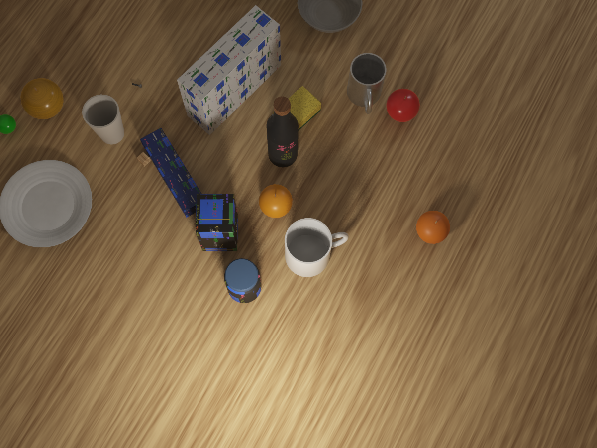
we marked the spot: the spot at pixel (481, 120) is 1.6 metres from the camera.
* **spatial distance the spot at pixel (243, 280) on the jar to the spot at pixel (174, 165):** 0.3 metres
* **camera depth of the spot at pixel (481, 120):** 1.6 metres
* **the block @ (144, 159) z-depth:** 1.5 metres
